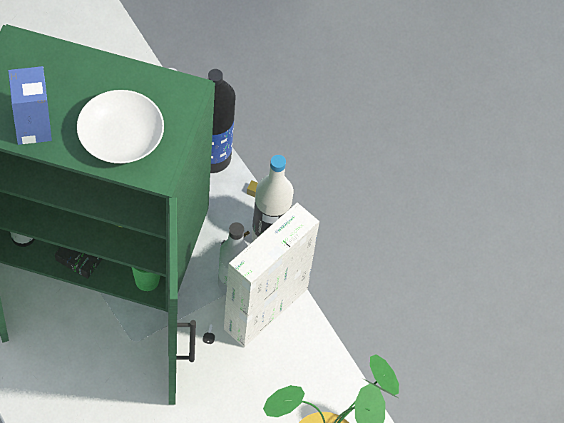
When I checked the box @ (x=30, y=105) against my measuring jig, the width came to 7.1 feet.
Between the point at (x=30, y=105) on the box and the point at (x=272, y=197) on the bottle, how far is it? 2 feet
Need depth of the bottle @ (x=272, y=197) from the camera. 10.4 feet
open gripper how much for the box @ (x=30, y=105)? It looks closer to 0.2 feet, so I'd double-check that 7.1 feet.
